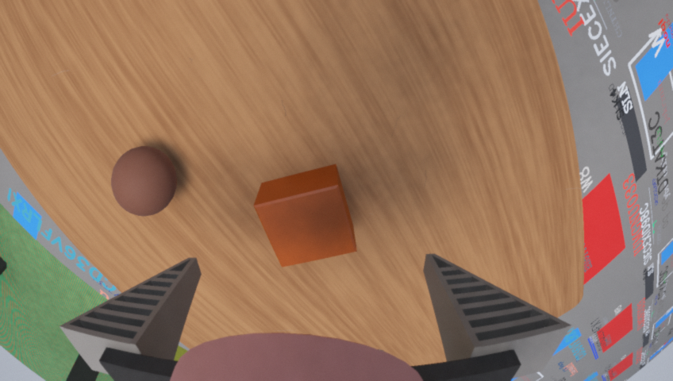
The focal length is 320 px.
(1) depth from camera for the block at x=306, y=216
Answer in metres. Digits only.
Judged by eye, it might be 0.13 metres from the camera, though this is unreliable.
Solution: 0.167
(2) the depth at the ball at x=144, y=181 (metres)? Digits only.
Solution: 0.145
